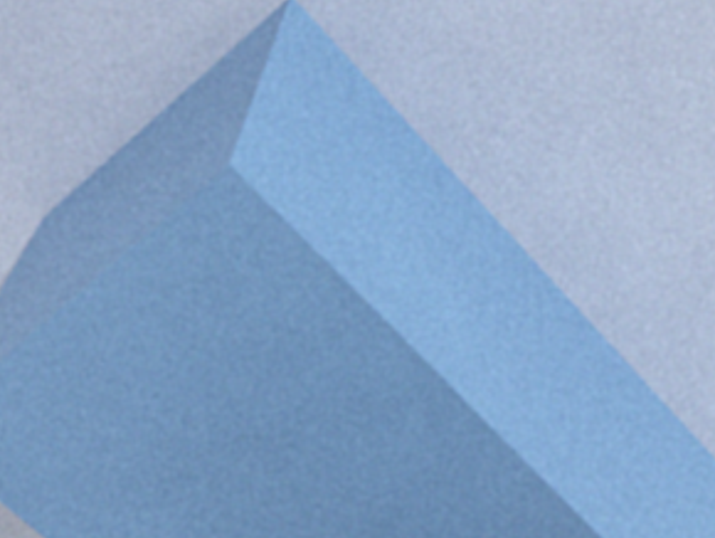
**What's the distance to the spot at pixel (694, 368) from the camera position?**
20.5 cm

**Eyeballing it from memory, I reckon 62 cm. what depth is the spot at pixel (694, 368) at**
20.5 cm

